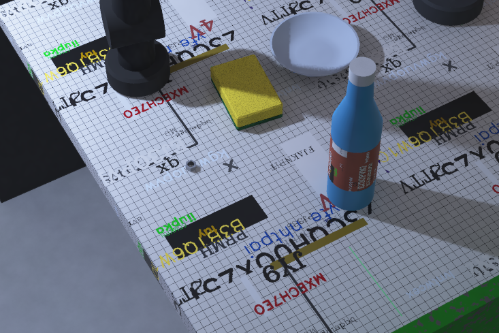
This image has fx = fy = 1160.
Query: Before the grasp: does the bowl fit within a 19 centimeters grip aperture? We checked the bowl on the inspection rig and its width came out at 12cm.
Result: Yep.
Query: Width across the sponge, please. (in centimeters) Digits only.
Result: 7
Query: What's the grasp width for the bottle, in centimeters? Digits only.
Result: 6
